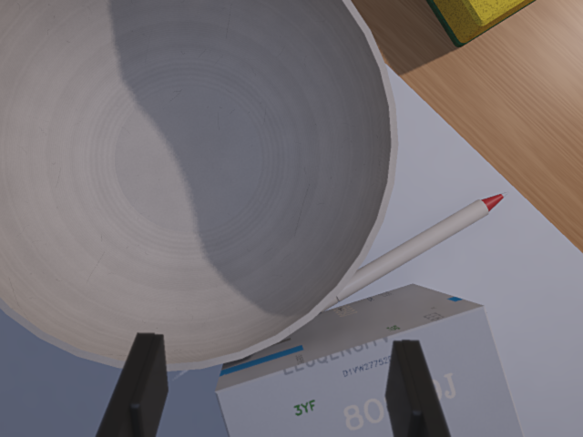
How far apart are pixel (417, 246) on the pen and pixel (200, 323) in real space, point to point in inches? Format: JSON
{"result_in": 4.7}
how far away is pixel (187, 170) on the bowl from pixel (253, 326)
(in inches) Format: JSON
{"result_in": 3.7}
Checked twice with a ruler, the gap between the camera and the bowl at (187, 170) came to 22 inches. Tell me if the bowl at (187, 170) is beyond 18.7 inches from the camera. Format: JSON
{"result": true}
